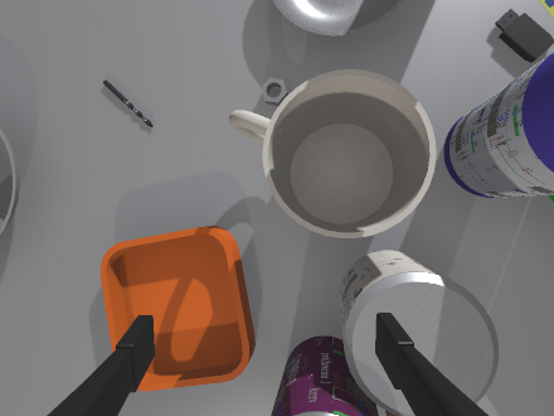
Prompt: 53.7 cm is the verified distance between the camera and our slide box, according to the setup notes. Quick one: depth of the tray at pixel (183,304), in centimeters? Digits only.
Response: 32

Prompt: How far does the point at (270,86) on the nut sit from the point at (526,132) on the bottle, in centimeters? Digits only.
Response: 19.1

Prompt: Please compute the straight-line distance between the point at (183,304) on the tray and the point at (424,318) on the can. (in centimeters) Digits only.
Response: 20.2

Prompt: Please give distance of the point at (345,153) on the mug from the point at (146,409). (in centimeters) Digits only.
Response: 27.5

